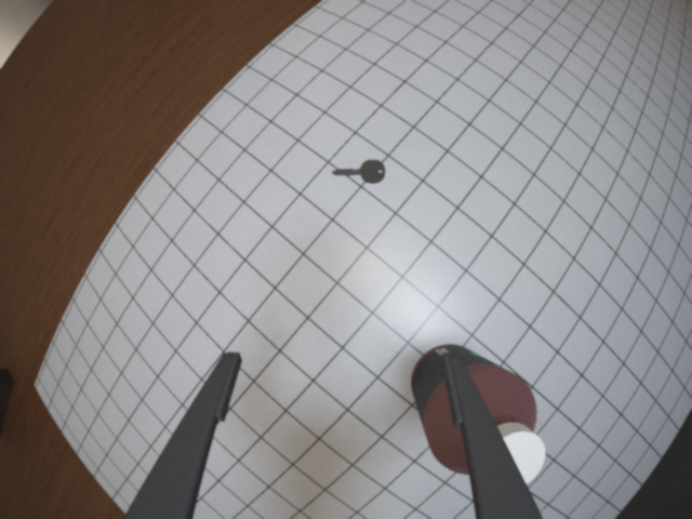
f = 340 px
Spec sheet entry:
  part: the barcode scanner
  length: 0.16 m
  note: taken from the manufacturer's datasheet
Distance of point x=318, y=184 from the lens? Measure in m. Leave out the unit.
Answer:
0.32
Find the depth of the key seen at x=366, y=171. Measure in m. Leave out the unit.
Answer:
0.31
